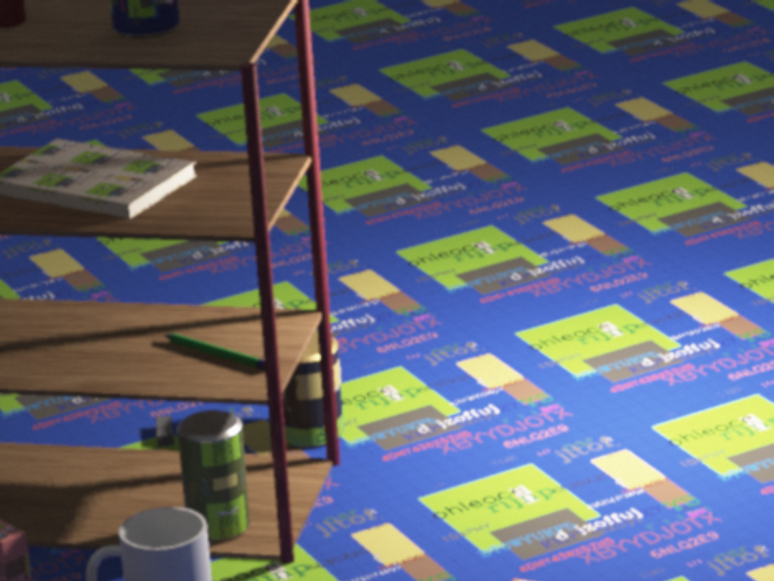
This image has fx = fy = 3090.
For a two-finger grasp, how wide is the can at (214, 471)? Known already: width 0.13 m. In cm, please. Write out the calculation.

Physical size ≈ 13.0 cm (from the question)
No estimate is needed, so the answer is 13.0 cm.
